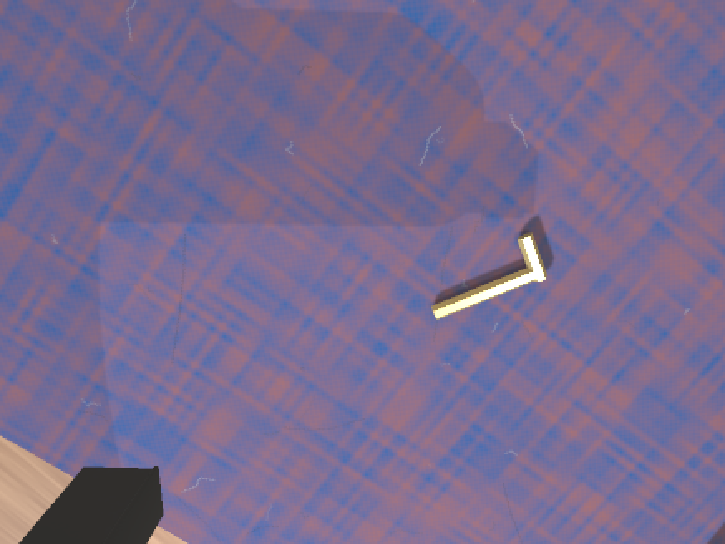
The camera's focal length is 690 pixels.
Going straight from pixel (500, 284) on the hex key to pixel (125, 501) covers 144 mm.
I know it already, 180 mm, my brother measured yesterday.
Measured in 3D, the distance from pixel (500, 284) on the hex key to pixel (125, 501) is 180 mm.
